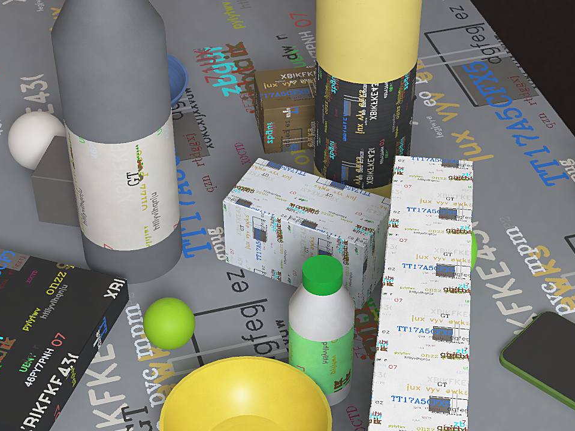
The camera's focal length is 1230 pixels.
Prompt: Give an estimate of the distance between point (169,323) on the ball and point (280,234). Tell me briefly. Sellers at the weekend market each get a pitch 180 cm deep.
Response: Just about 12.5 cm.

